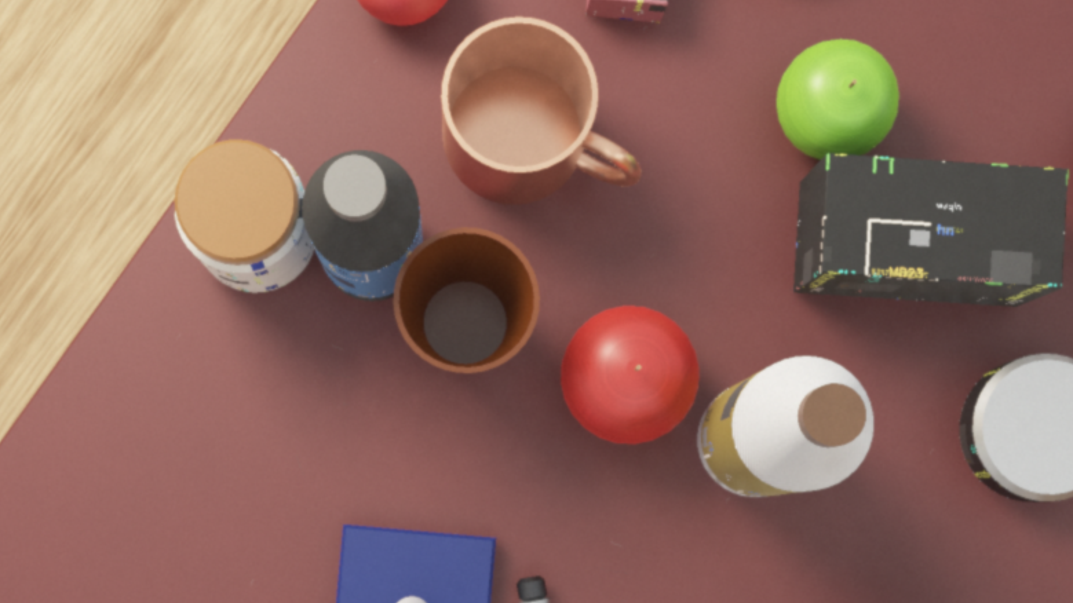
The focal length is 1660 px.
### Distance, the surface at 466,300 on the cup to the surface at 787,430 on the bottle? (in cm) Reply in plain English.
The distance from the surface at 466,300 on the cup to the surface at 787,430 on the bottle is 24.8 centimetres.

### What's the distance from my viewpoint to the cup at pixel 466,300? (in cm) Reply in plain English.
The depth at the cup at pixel 466,300 is 98.7 centimetres.

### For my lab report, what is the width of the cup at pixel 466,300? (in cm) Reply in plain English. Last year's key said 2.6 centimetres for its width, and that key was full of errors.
Width-wise, the cup at pixel 466,300 comes in at 7.9 centimetres.

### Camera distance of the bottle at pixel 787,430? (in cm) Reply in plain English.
Along the camera's viewing axis, the bottle at pixel 787,430 is 81.2 centimetres out.

